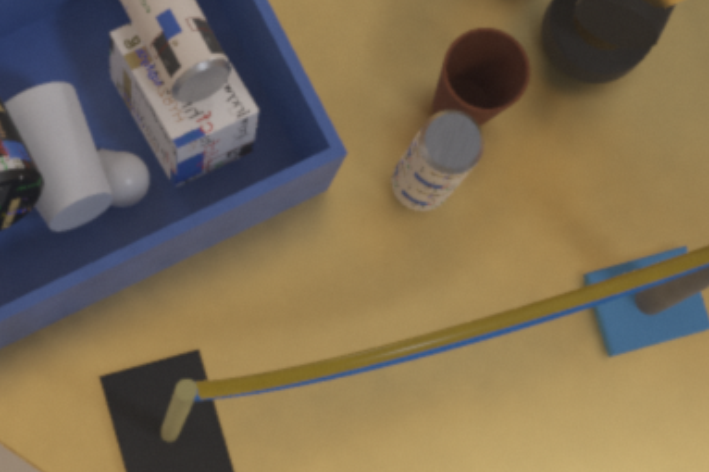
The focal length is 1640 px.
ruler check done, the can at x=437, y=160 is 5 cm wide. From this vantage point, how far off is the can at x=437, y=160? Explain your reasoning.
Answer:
Real size = 5.0 cm (your figure)
Endpoints: (411, 143), (463, 178)
Size in the image = √((463 - 411)² + (178 - 143)²) = 63 px
Distance = focal length · real size / size in the image = 1640 · 5.0 / 63 = 130.2 cm
